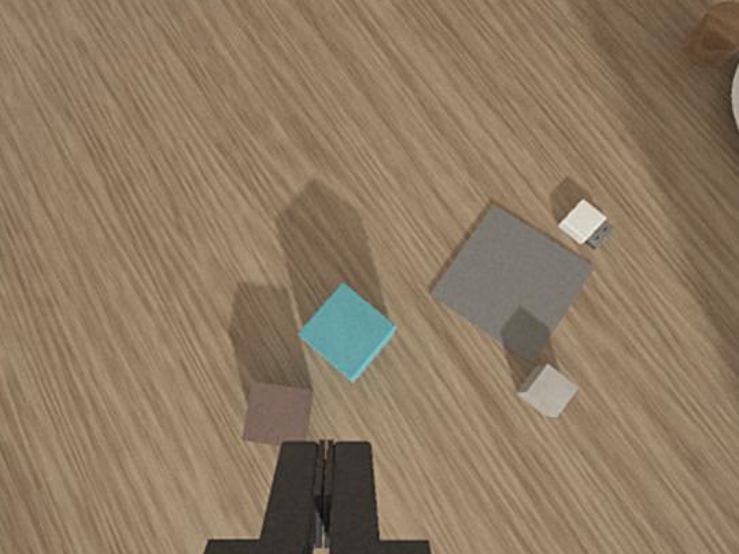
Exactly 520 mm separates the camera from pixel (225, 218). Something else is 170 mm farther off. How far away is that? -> 690 mm
